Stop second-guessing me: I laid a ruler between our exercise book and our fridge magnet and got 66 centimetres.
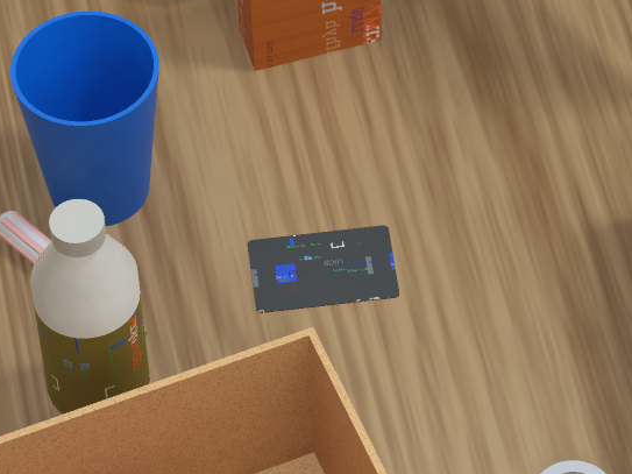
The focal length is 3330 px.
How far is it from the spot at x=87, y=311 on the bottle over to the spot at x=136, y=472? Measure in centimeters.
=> 10 centimetres.
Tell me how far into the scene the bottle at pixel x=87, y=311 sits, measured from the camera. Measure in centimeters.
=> 183 centimetres.
